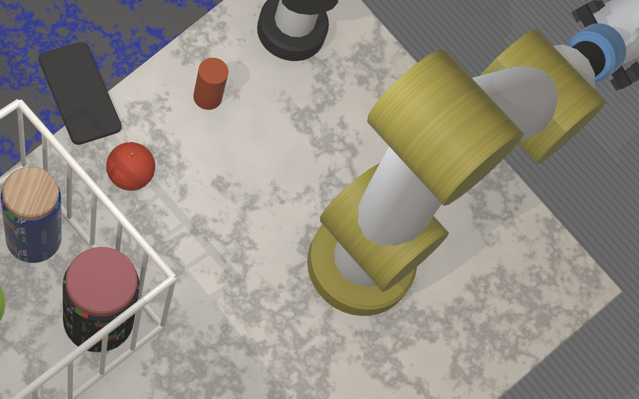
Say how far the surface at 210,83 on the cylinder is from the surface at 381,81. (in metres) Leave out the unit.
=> 0.27
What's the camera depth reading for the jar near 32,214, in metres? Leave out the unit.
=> 1.4
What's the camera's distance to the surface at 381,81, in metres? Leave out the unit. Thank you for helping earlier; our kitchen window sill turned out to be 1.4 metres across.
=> 1.73
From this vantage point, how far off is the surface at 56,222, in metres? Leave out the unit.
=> 1.45
